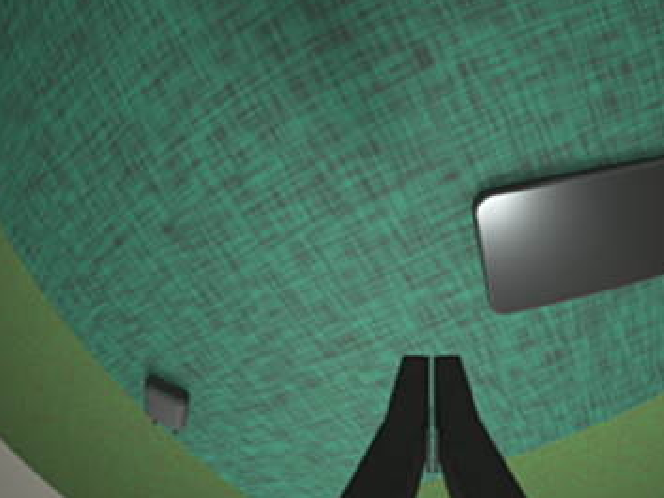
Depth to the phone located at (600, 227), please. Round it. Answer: Approx. 17 cm.
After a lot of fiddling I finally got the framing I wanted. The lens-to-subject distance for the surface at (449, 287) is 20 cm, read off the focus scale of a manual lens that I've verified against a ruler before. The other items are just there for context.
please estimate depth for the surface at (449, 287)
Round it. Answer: 20 cm.
